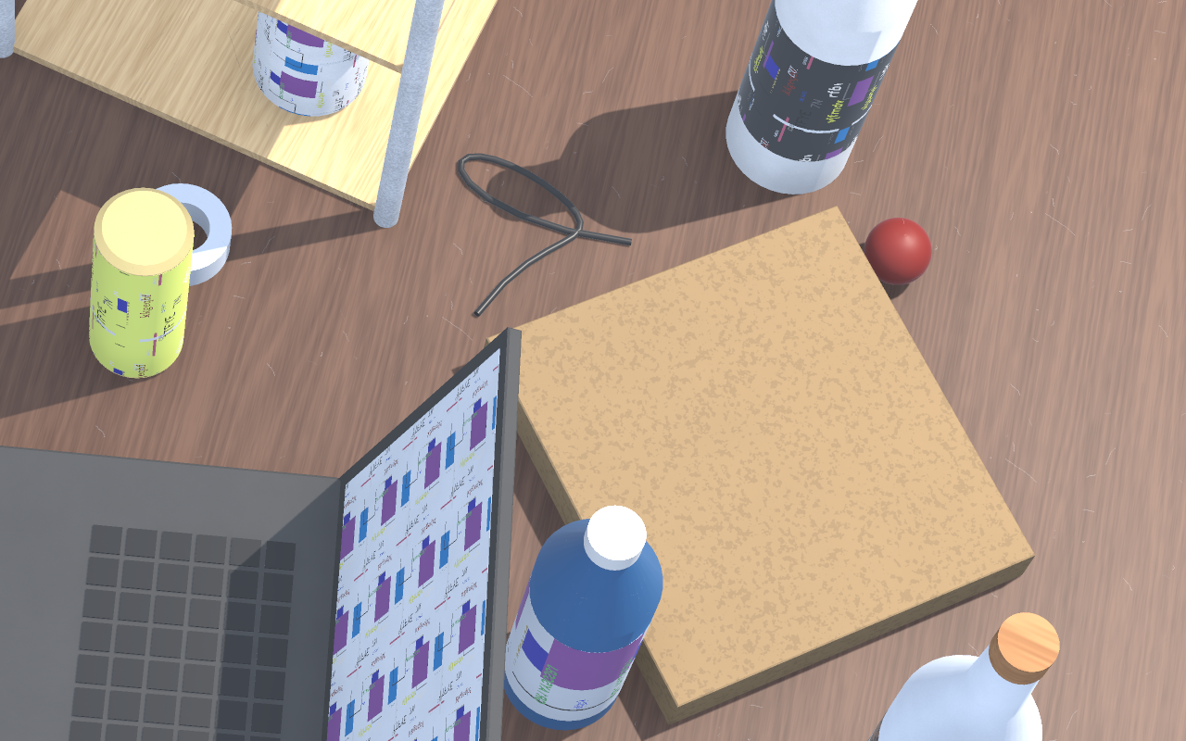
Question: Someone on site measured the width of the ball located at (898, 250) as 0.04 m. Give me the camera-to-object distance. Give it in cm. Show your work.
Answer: Actual size ≈ 4.0 cm (as stated)
Edge pixels: (871, 266), (927, 235)
Size in pixels = √((927 − 871)² + (266 − 235)²) = 64 px
Focal length ≈ 3470 px
Depth = focal length × actual size ÷ size in pixels = 3470 × 4.0 ÷ 64 = 216.9 cm
